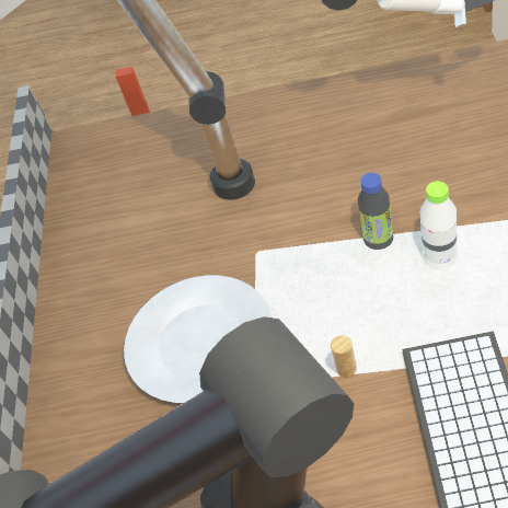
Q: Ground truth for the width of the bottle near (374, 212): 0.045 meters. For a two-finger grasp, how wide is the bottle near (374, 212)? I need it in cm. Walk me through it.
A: Physical size ≈ 4.5 cm (your figure)
So the width is 4.5 cm.
